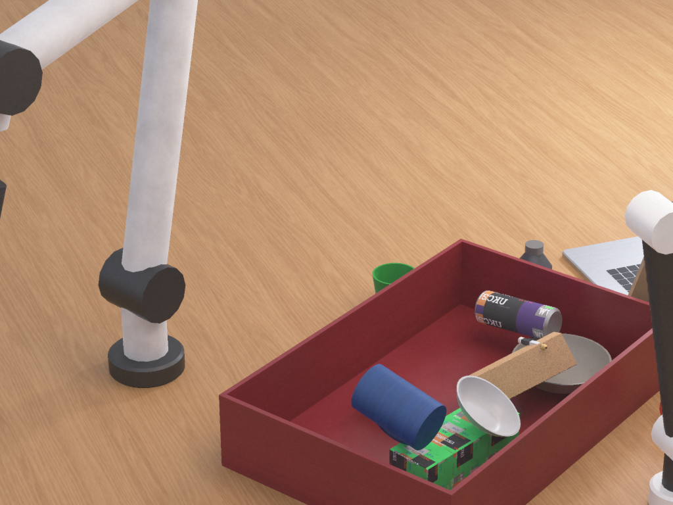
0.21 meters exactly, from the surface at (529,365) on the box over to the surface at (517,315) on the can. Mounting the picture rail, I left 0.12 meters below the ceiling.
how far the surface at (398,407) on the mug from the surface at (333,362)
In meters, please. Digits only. 0.4
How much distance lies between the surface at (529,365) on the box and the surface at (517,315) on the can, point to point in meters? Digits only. 0.21
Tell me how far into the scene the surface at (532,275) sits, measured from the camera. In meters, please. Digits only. 3.7
